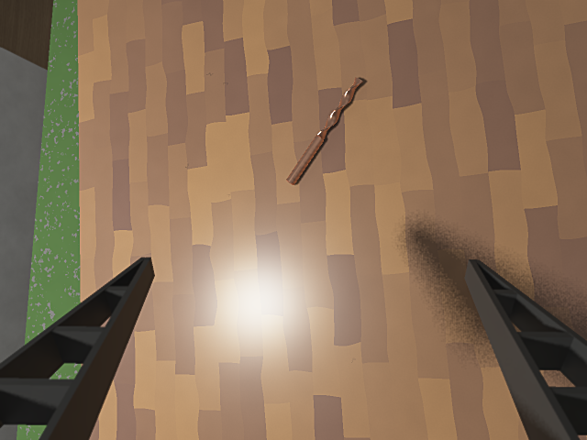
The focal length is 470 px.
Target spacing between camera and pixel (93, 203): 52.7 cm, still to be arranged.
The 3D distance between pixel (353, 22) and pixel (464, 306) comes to 18.2 cm.
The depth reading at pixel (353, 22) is 29 cm.
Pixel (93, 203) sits 33.8 cm from the camera.
